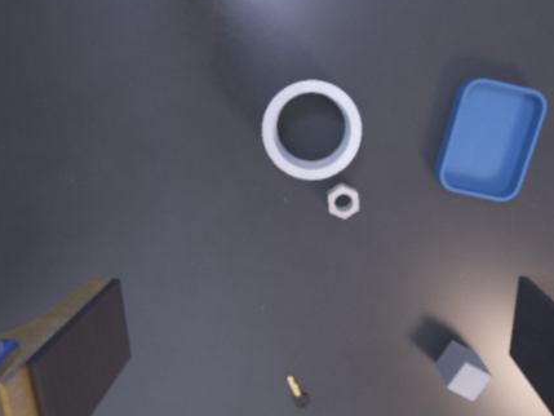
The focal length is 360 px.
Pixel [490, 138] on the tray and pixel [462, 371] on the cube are 26.8 centimetres apart.
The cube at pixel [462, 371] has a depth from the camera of 41.5 centimetres.
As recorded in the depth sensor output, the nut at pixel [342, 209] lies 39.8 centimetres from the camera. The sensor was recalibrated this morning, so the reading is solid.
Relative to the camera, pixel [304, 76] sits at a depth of 36.7 centimetres.
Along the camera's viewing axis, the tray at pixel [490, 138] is 36.7 centimetres out.
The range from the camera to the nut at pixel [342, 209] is 39.8 centimetres.
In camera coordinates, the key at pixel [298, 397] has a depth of 48.5 centimetres.
